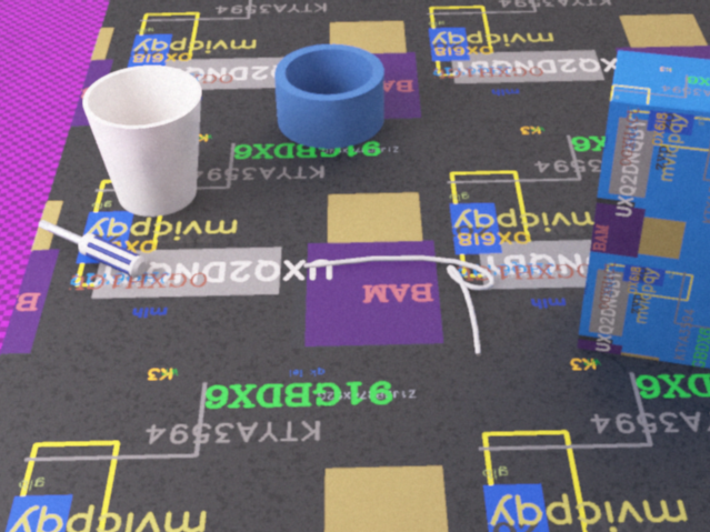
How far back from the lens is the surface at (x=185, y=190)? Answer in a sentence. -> The surface at (x=185, y=190) sits 951 millimeters from the camera.
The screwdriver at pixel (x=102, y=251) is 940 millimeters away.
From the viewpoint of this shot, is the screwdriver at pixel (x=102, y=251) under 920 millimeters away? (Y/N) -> N
